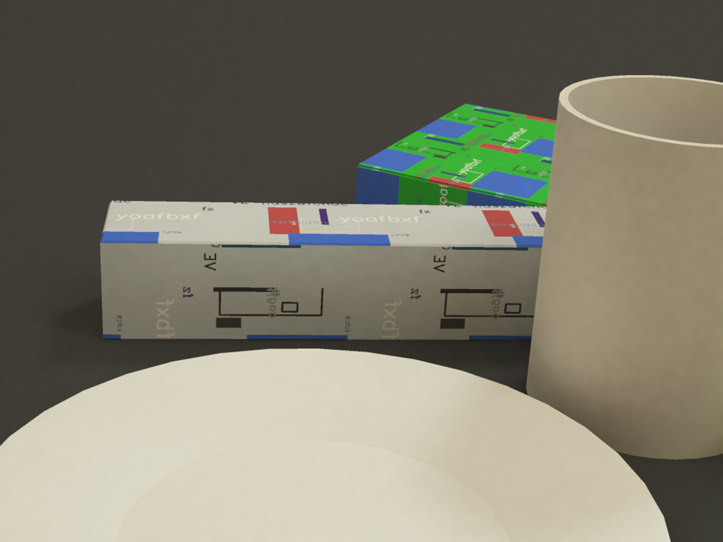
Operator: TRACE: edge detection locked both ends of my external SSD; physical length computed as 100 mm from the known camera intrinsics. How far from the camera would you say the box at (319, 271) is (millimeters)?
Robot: 501
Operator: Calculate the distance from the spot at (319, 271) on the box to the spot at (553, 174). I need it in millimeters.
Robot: 105
